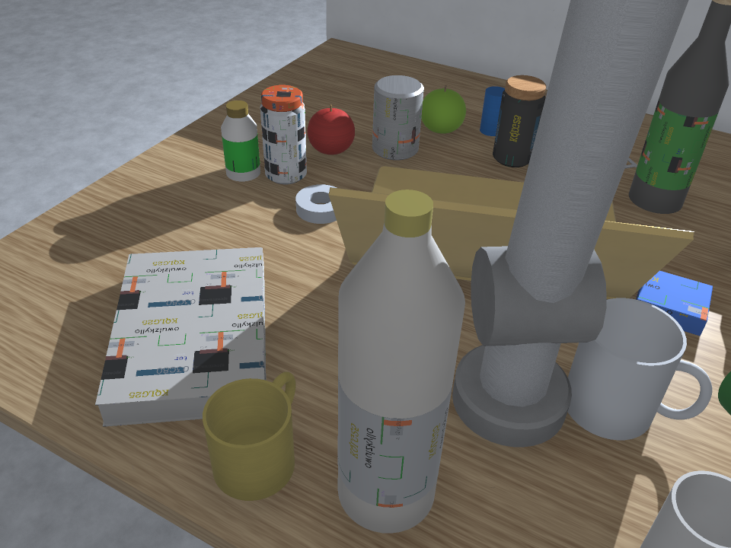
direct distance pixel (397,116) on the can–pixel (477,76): 14.8 in
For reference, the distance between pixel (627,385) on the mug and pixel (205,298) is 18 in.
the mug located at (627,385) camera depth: 25.5 in
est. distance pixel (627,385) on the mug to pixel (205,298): 18 in
